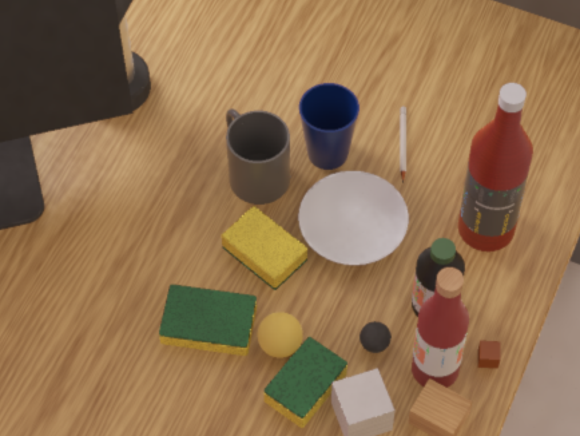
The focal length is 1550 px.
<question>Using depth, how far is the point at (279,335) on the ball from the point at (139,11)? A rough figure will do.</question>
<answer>2 ft</answer>
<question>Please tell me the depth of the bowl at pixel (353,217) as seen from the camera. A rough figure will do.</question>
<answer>7 ft</answer>
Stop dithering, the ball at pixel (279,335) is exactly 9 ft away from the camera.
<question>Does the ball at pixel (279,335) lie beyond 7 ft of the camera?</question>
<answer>Yes</answer>
